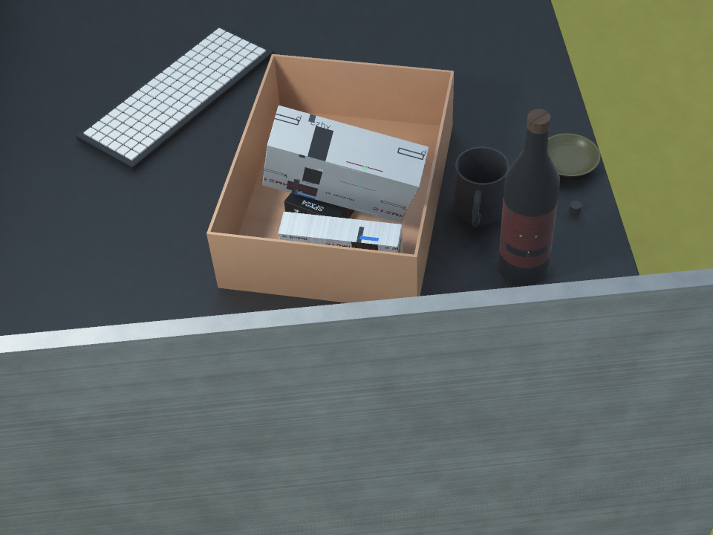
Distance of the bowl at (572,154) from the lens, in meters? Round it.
Roughly 1.9 metres from the viewpoint.
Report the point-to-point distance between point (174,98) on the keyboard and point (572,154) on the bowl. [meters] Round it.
roughly 0.7 metres
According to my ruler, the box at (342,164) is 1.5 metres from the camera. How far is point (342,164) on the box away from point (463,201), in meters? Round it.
I get 0.3 metres.
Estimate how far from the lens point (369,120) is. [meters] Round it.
1.9 metres.
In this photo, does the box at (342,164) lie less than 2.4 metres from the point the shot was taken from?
Yes
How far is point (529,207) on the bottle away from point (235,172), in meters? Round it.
It comes to 0.4 metres.
